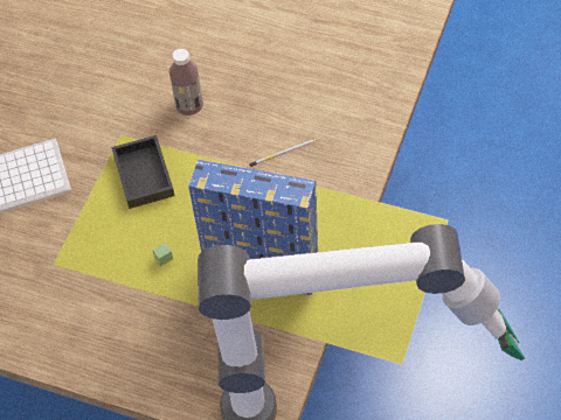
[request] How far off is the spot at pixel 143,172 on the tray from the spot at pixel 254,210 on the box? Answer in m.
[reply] Approx. 0.43 metres
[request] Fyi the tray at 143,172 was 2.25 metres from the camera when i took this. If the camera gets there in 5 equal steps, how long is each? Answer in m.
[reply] 0.45 metres
